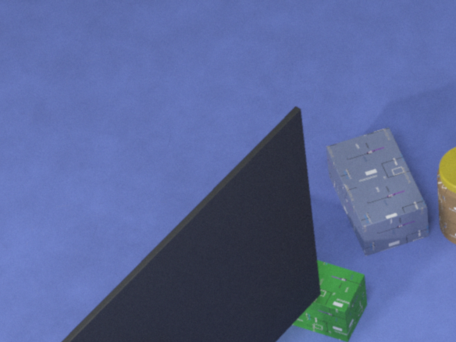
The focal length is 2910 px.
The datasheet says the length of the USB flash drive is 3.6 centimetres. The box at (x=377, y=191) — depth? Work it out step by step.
Actual span: about 16.3 cm
Endpoints: (353, 138), (401, 244)
Apparent span = sqrt((401 - 353)^2 + (244 - 138)^2) = 116 px
Distance = focal length * actual span / apparent span = 2910 * 16.3 / 116 = 408.9 cm
